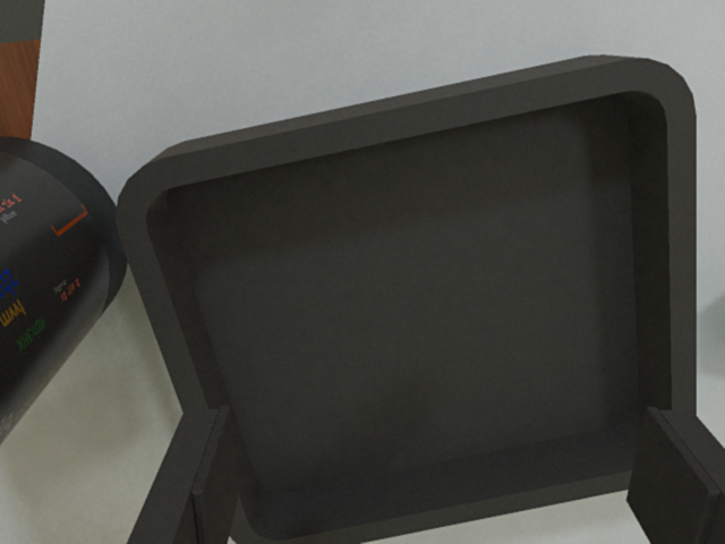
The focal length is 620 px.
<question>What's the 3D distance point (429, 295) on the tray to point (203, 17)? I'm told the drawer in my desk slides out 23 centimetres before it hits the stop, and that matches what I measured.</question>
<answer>roughly 8 centimetres</answer>
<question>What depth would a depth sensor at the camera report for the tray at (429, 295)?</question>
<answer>roughly 16 centimetres</answer>
